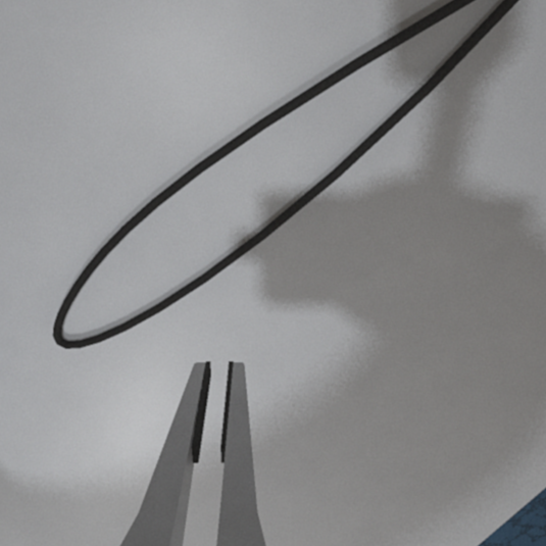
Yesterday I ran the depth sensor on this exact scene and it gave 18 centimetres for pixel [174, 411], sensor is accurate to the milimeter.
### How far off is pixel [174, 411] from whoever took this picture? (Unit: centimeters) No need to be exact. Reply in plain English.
The stated value is 18 centimetres.

